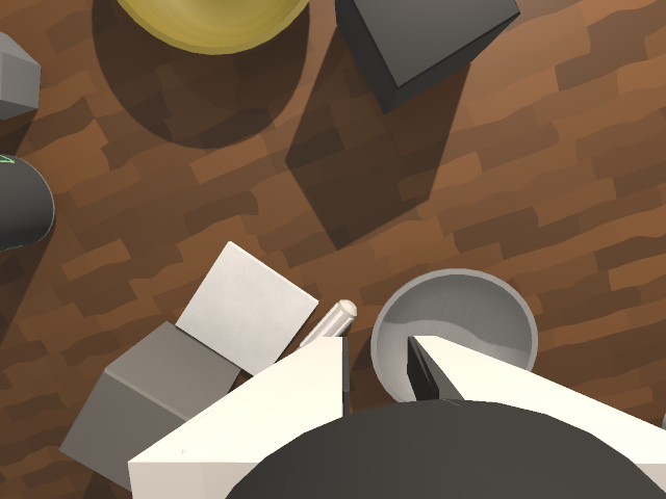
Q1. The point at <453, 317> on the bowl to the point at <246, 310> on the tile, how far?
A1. ~122 mm.

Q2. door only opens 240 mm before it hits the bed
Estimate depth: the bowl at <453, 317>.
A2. ~192 mm.

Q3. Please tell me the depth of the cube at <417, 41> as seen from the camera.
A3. ~123 mm.

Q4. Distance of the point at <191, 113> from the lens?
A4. ~180 mm.

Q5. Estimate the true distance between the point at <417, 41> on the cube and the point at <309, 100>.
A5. ~69 mm.

